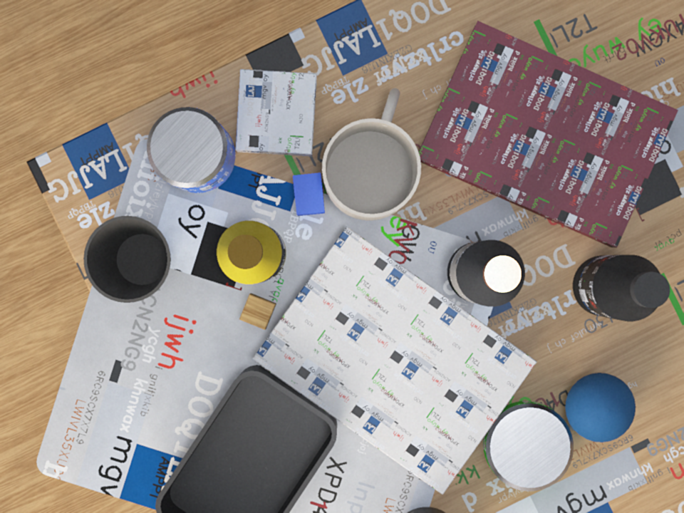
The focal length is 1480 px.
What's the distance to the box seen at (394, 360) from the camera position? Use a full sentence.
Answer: The box seen at (394, 360) sits 4.6 ft from the camera.
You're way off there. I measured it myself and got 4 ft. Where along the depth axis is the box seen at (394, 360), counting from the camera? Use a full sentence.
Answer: The box seen at (394, 360) is at a depth of 4 ft.
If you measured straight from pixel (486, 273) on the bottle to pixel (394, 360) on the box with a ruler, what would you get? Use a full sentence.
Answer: From pixel (486, 273) on the bottle to pixel (394, 360) on the box it is 0.6 ft.
